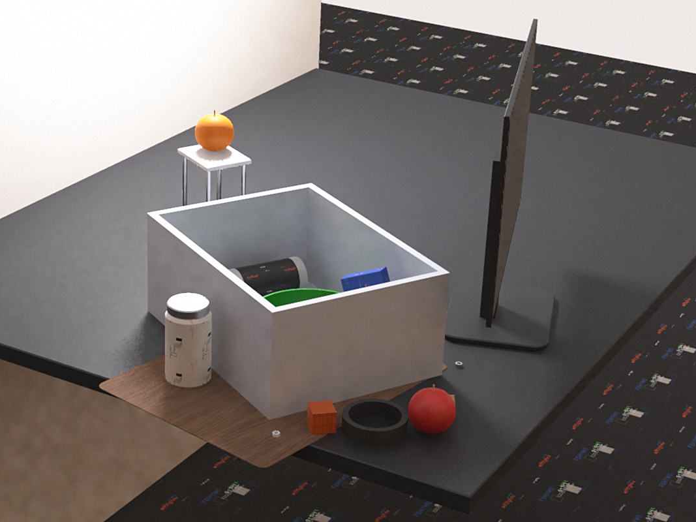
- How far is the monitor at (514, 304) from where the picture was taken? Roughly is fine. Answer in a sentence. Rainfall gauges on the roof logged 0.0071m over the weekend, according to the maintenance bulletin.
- I'd estimate 2.7m.
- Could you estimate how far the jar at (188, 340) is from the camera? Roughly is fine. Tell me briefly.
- 2.3m.
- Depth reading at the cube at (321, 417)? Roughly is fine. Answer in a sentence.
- Its depth is about 2.3m.
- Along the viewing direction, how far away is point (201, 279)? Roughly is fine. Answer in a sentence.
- The camera is 2.4m from point (201, 279).
